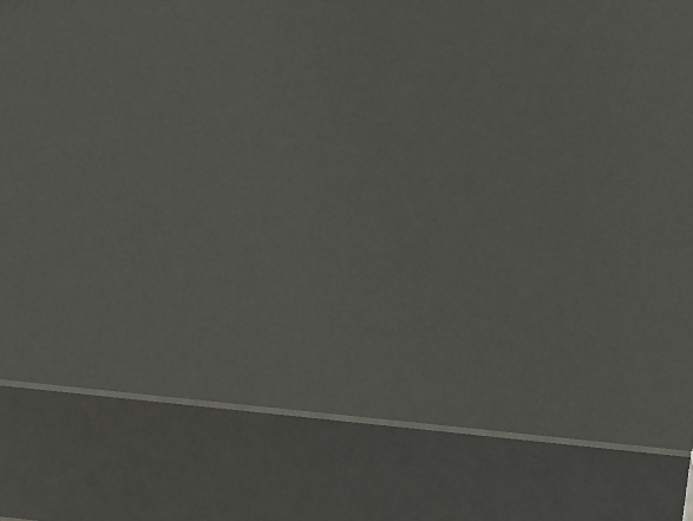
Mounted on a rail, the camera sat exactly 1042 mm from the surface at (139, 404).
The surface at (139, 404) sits 1042 mm from the camera.
